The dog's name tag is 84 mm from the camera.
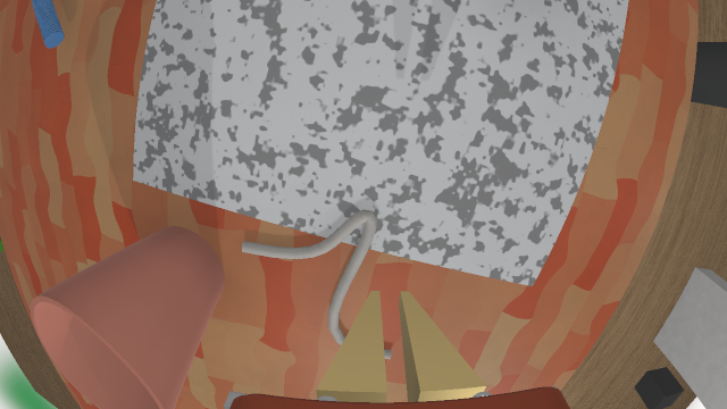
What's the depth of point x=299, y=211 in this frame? Roughly 175 mm.
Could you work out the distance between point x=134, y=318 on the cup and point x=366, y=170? Roughly 132 mm.
